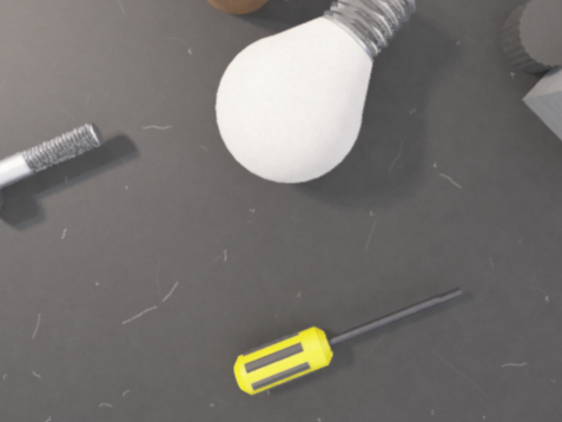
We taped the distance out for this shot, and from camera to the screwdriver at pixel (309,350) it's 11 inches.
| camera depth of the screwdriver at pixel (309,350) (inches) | 11 |
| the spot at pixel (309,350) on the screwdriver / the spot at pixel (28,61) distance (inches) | 8 |
